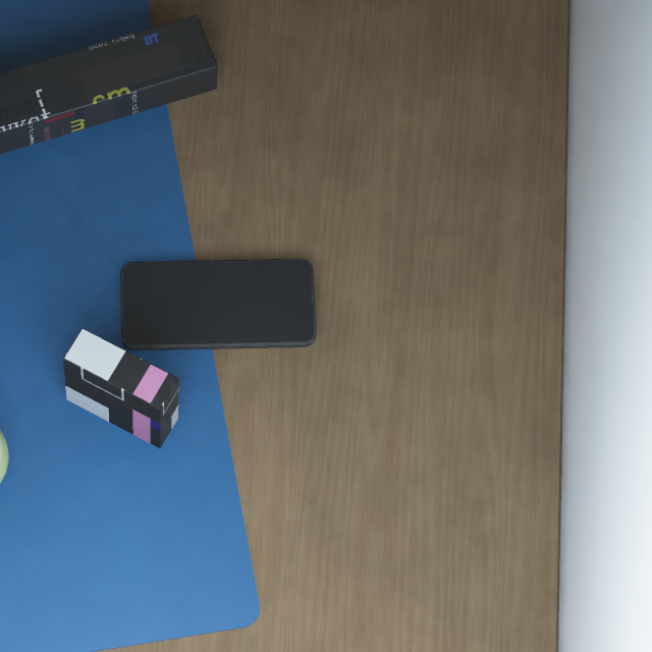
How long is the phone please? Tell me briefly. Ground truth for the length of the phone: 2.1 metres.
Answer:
I think there's been a mix-up: it looks like 0.14 metres, not 2.1 metres.
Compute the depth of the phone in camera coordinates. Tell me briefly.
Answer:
Roughly 1.74 metres from the viewpoint.
